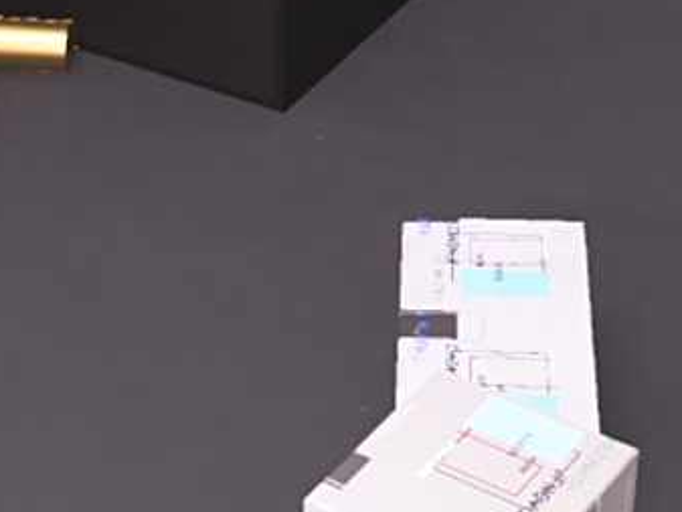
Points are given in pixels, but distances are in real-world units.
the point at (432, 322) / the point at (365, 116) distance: 0.276 m.
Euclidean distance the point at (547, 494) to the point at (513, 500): 0.01 m.
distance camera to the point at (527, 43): 1.211 m.
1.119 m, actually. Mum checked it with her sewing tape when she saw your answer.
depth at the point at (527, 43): 1.119 m.
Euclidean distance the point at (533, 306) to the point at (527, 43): 0.311 m.
